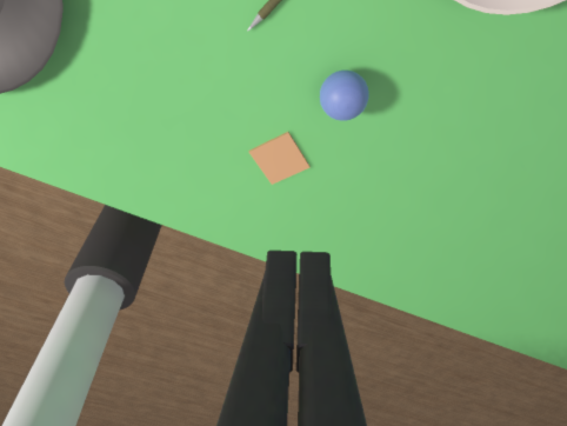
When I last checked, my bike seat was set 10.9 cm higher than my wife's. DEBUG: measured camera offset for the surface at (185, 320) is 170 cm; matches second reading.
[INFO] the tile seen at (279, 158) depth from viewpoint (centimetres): 36.4
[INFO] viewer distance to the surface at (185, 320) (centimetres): 170
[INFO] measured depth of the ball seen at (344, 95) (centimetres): 29.5
